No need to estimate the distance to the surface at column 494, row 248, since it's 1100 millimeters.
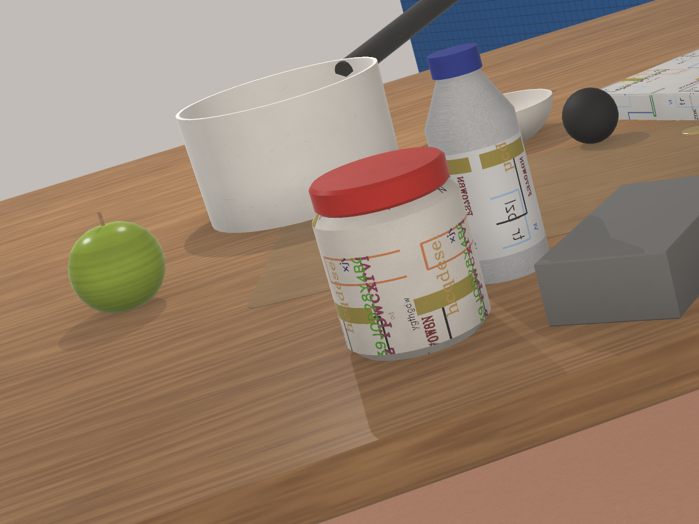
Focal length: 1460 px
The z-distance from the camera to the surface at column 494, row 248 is 1100 millimeters.
